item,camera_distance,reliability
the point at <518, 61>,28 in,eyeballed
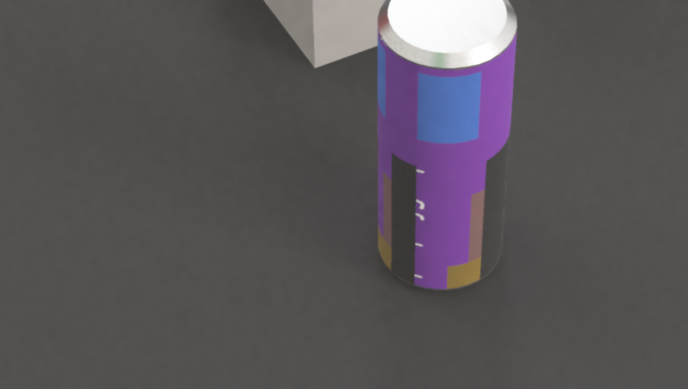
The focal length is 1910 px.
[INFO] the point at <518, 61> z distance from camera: 36 in
